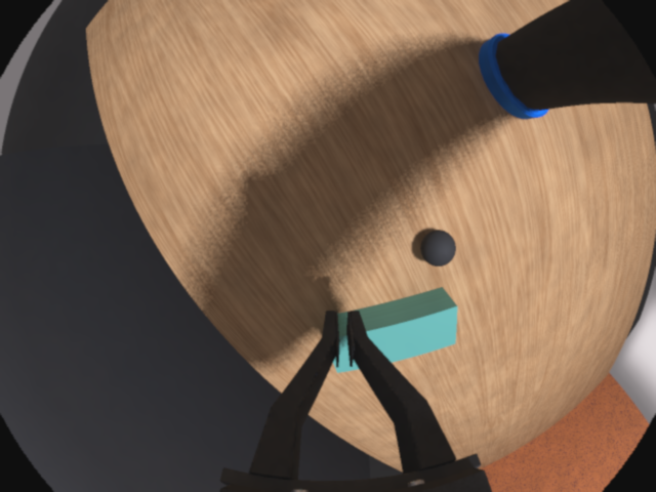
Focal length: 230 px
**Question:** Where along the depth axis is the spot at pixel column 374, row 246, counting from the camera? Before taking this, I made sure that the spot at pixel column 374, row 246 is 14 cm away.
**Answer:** 14 cm

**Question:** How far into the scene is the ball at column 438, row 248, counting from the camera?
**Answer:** 11.7 cm

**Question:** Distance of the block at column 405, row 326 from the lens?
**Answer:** 12.9 cm

